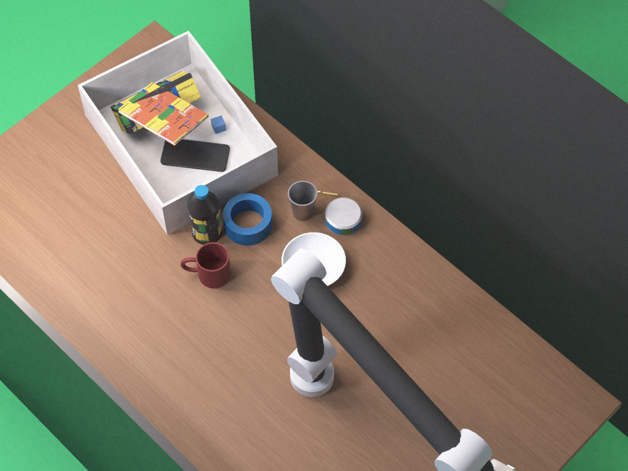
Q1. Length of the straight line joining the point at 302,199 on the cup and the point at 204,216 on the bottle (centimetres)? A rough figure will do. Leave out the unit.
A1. 26

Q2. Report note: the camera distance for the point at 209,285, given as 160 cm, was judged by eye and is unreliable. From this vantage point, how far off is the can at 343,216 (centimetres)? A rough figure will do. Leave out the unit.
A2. 296

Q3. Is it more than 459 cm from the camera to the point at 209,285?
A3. no

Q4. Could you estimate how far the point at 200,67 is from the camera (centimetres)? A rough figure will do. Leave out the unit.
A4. 317

